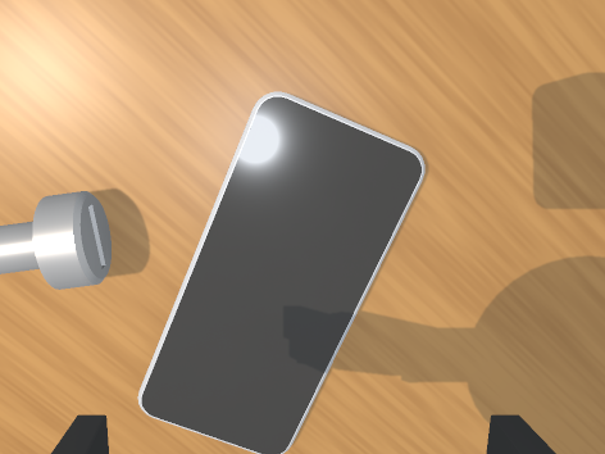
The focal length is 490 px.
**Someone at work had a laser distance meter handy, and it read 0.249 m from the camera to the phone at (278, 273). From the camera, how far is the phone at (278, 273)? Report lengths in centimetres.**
In camera coordinates, the phone at (278, 273) has a depth of 24.9 centimetres.

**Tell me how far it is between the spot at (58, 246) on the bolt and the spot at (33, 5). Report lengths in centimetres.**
The segment joining the spot at (58, 246) on the bolt and the spot at (33, 5) has a length of 11.3 centimetres.

